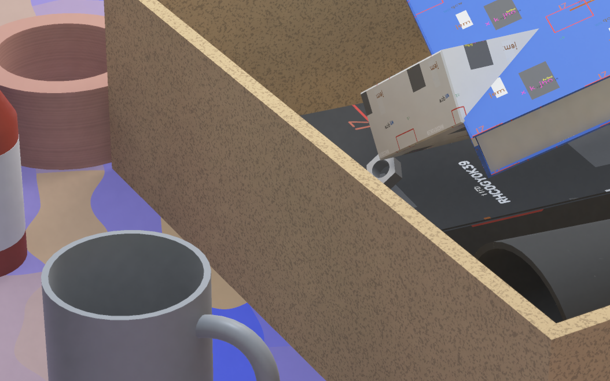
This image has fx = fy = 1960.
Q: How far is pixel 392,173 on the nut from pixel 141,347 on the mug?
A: It's about 24.1 cm.
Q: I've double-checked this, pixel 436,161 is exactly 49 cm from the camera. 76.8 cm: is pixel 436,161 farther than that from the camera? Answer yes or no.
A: no
